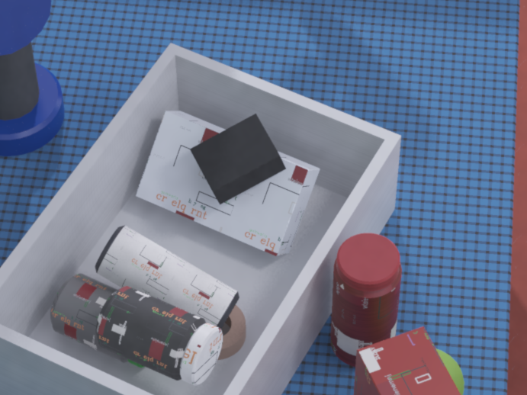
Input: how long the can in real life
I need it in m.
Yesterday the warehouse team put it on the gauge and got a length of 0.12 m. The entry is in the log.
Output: 0.12
